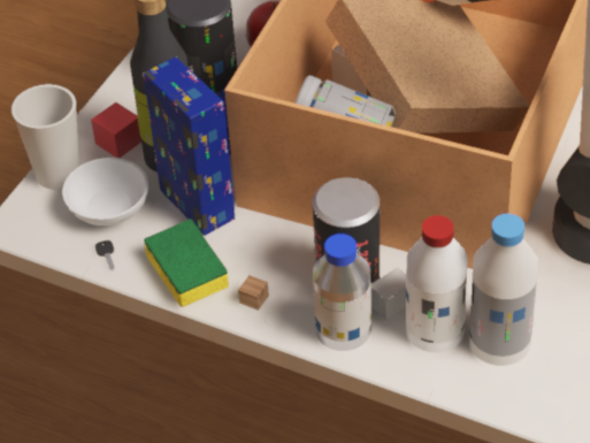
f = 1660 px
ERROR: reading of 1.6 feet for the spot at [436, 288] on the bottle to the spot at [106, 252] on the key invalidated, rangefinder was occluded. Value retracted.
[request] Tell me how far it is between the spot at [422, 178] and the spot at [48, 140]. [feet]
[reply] 1.3 feet
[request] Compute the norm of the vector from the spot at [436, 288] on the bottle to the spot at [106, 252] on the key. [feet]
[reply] 1.2 feet
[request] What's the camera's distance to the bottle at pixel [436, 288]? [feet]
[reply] 5.2 feet
